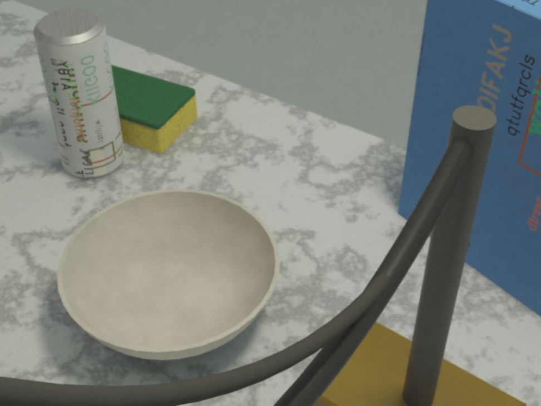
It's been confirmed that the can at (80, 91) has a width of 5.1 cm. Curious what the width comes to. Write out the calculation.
True span: about 5.1 cm, as given
So the width is 5.1 cm.
